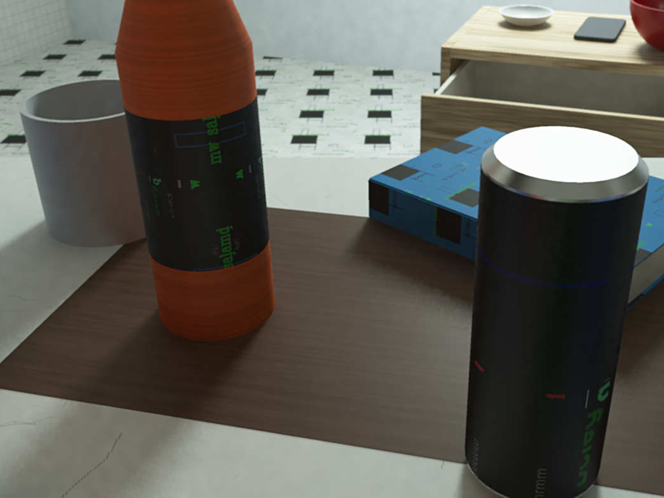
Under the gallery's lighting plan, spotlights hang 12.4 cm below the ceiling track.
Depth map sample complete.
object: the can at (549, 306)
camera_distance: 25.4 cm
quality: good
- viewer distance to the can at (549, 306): 25.4 cm
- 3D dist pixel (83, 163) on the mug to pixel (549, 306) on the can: 30.6 cm
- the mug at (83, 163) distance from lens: 46.6 cm
